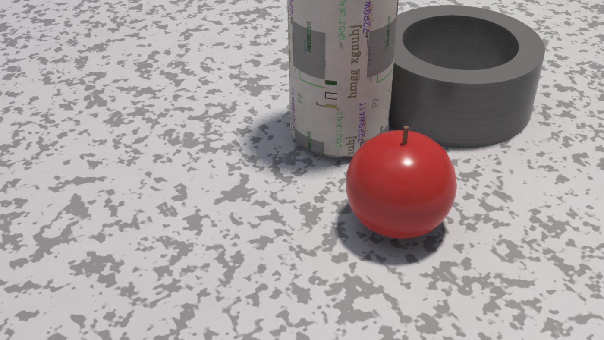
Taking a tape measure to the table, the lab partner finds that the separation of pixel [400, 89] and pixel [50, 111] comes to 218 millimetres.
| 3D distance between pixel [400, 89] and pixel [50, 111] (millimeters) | 218 |
